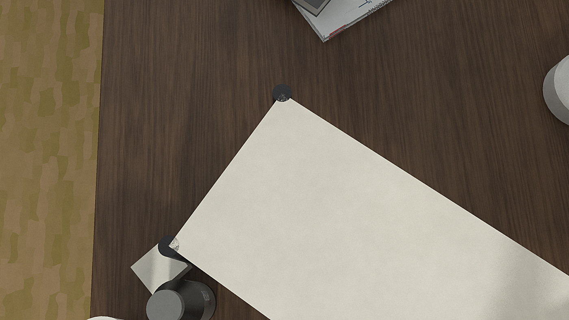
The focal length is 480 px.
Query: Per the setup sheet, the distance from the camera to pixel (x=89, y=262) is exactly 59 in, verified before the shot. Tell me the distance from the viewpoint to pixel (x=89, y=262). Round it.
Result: 59 in.
